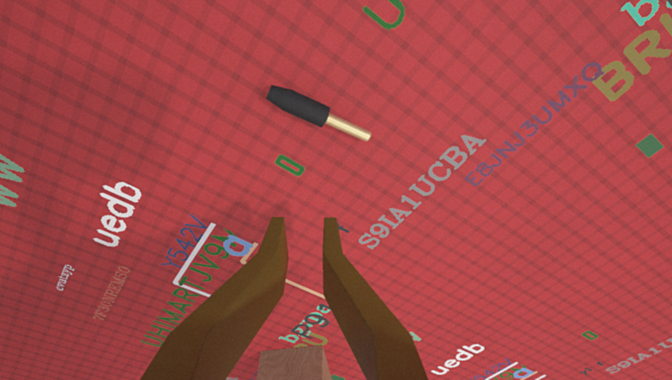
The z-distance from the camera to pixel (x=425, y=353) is 0.22 m.
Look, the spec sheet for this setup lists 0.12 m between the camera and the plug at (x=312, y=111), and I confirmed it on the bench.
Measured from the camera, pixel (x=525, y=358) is 0.231 m away.
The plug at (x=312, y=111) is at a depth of 0.12 m.
